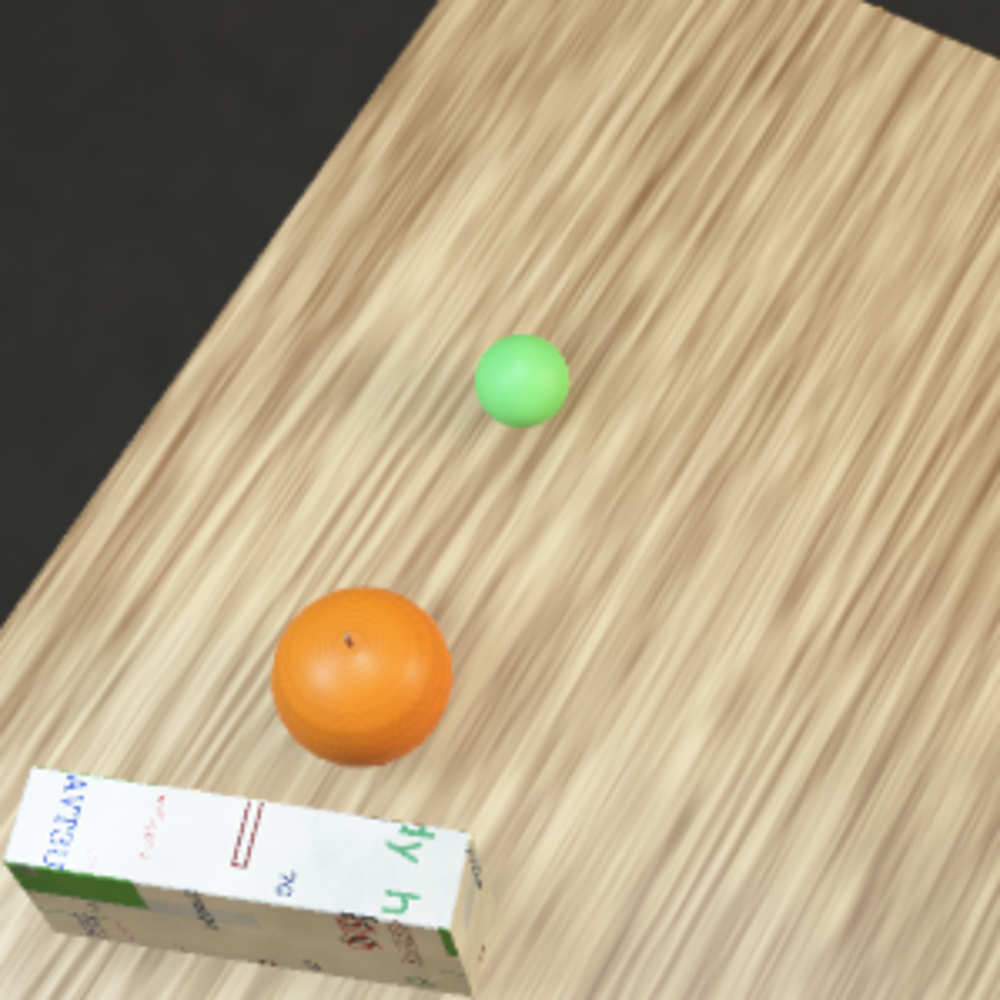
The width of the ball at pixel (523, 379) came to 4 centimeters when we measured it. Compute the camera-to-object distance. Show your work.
True size ~ 4.0 cm, as given
Opposite edges: (476, 381), (566, 381)
Size in the image = 566 - 476 = 90 px
Focal length ~ 3100 px
Distance from the camera = focal length * true size / size in the image = 3100 * 4.0 / 90 = 137.8 cm
